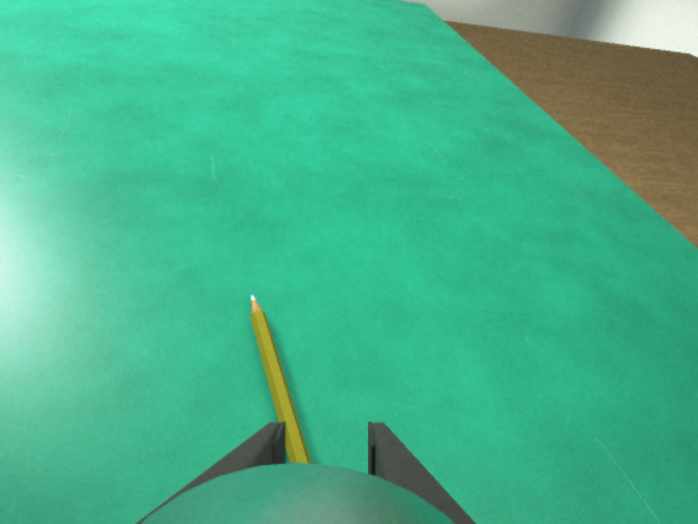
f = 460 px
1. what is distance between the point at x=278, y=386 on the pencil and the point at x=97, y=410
~6.8 centimeters.
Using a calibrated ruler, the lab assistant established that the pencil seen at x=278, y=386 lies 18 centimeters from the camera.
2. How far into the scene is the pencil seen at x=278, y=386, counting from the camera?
18 centimeters.
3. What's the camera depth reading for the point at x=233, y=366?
~19.2 centimeters.
